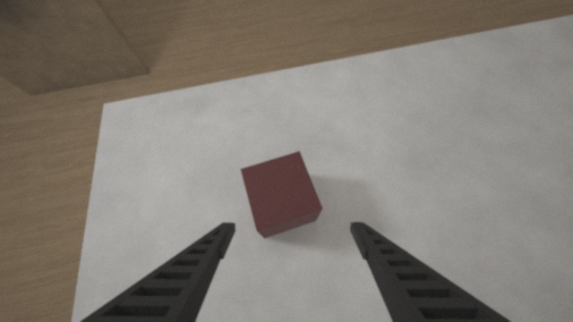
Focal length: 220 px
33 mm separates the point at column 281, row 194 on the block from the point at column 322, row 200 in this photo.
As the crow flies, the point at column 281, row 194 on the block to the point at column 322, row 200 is 33 mm.
